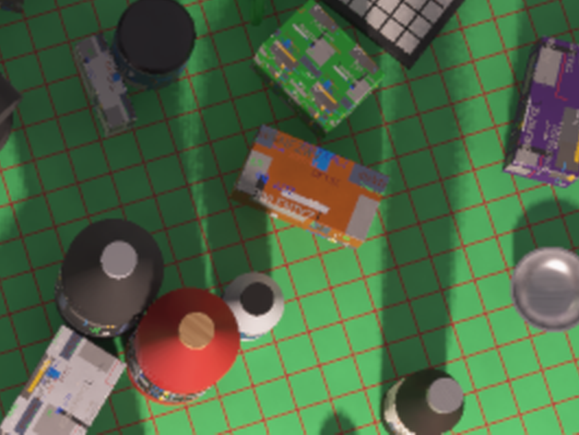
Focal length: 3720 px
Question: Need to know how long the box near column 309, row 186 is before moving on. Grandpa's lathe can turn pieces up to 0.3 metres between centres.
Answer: 0.13 metres

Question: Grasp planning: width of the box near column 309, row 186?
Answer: 0.07 metres

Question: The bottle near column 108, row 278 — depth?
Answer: 3.22 metres

